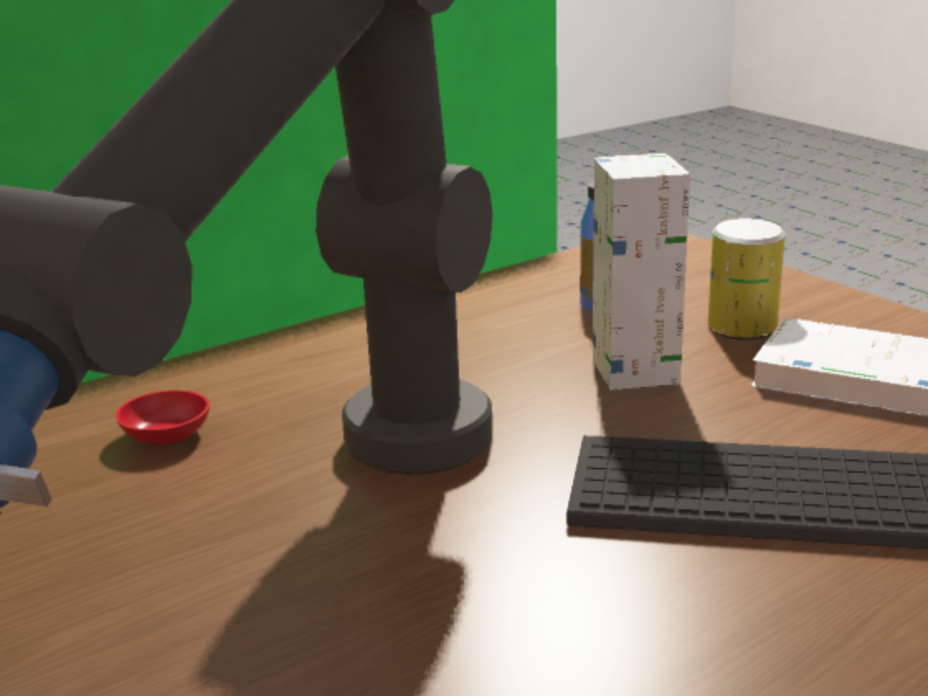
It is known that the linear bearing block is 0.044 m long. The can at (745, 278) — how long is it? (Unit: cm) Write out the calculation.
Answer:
Distance ~ 124.5 cm
Edge pixels: (742, 339), (749, 220)
Size in the image = sqrt((749 - 742)**2 + (339 - 220)**2) = 119 px
Focal length ~ 1200 px
Actual size = distance * size in the image / focal length = 124.5 * 119 / 1200 = 12.3 cm
